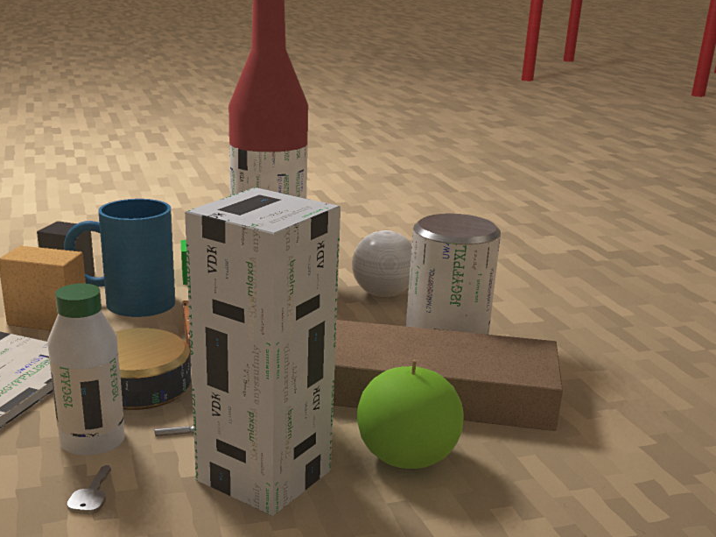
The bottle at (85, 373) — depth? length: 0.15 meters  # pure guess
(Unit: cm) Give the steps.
Actual size ≈ 12.1 cm
Edge pixels: (77, 284), (92, 453)
Apparent size = √((92 − 77)² + (453 − 284)²) = 170 px
Focal length ≈ 890 px
Depth = focal length × actual size / apparent size = 890 × 12.1 / 170 = 63.3 cm
